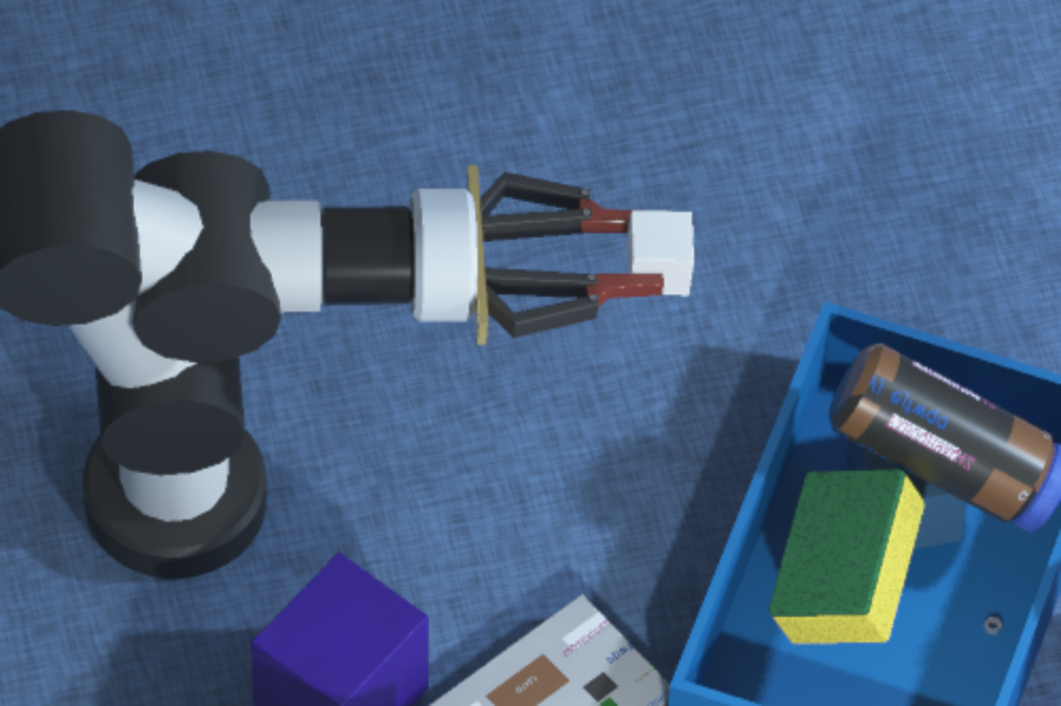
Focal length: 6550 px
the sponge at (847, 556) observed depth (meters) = 4.06
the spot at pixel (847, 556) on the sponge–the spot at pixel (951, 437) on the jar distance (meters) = 0.1
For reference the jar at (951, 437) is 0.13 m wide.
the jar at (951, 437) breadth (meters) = 0.13
